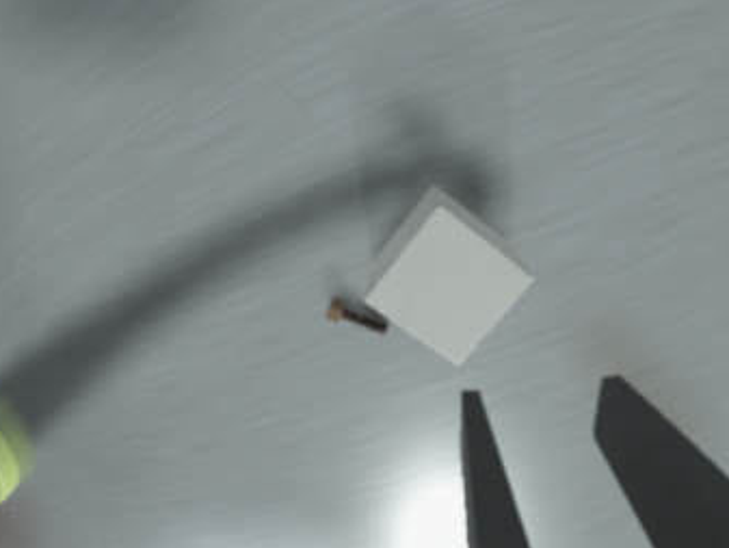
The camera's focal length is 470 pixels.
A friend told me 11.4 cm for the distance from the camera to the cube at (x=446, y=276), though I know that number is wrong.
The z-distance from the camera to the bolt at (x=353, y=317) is 18.9 cm.
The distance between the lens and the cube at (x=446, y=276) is 14.6 cm.
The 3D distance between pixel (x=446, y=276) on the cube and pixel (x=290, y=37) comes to 10.8 cm.
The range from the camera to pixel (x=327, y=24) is 16.1 cm.
